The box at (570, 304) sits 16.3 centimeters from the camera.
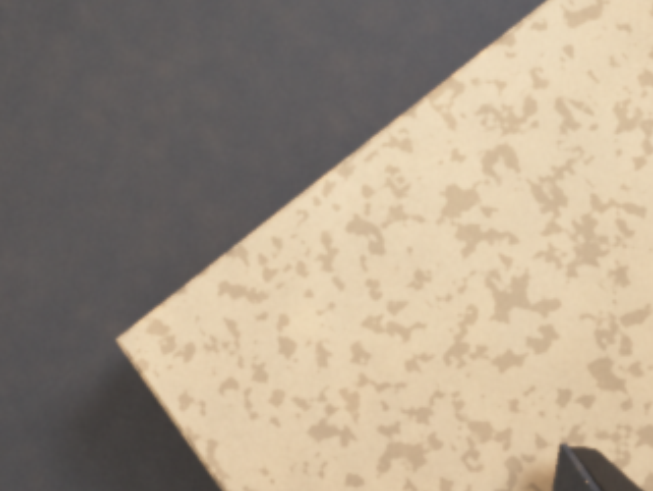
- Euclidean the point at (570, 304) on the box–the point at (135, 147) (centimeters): 11.2
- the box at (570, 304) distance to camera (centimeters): 16.3
